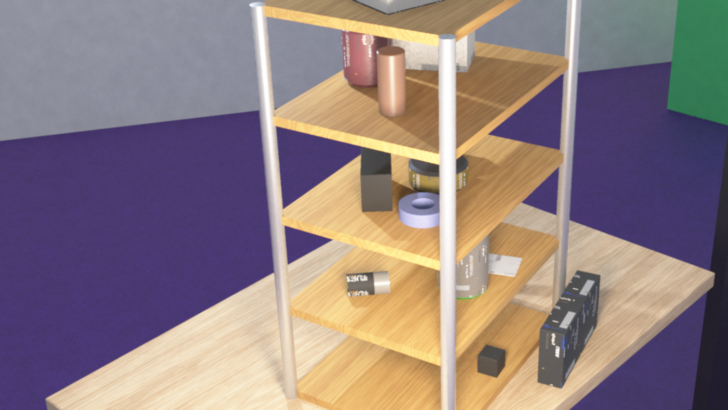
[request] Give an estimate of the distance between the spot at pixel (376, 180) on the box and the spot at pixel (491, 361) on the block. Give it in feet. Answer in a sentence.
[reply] It comes to 1.2 feet.
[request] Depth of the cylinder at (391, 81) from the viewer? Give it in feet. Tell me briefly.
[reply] Looks like 4.5 feet.
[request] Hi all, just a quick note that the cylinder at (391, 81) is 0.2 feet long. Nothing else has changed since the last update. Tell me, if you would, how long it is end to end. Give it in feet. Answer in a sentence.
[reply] It's 0.2 feet long.
